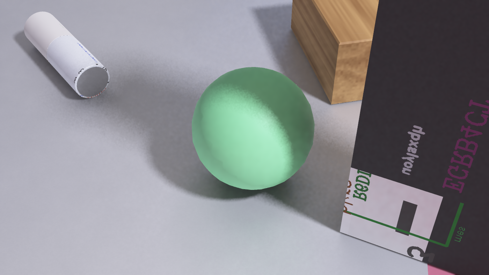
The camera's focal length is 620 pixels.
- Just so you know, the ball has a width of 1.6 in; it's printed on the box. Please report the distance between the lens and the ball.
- The depth is 7.6 in.
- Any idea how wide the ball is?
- 1.6 in
